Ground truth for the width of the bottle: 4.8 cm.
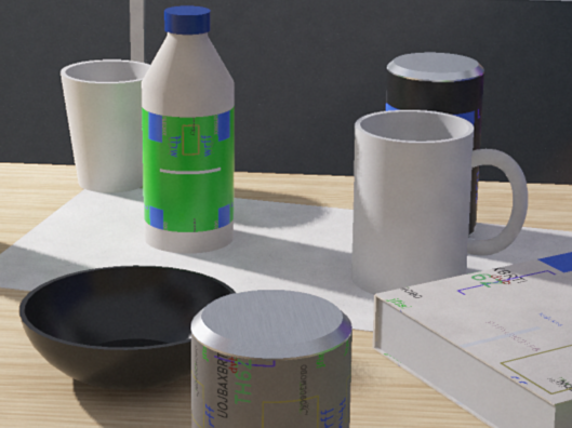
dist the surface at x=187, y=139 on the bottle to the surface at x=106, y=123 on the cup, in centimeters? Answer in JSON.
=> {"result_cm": 11.2}
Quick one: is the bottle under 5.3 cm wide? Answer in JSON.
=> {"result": true}
